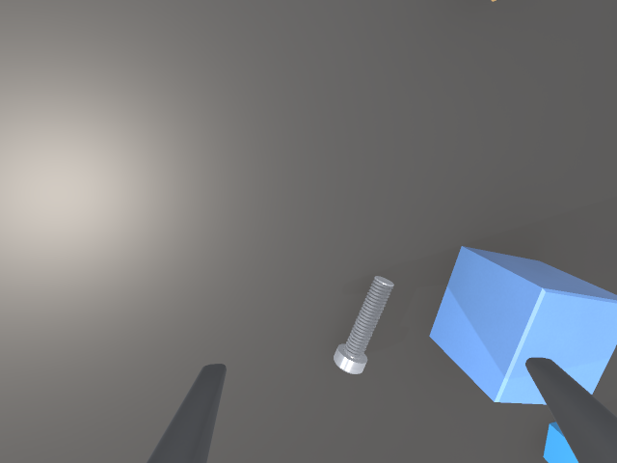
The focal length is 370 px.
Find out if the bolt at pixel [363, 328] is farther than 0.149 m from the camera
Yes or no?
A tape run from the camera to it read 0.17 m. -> Yes
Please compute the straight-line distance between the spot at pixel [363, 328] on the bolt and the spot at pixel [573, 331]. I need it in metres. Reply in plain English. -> Measured in 3D, the distance from the spot at pixel [363, 328] on the bolt to the spot at pixel [573, 331] is 0.082 m.
